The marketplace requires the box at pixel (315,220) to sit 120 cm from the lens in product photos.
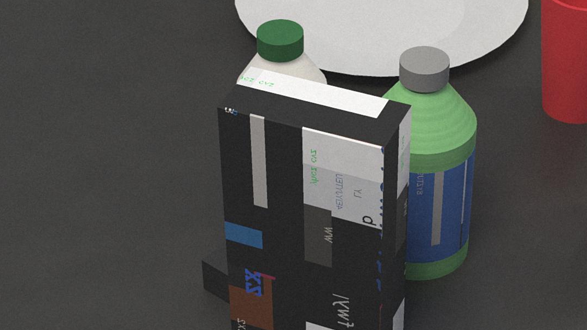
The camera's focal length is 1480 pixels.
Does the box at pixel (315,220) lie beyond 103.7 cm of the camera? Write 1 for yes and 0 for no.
0
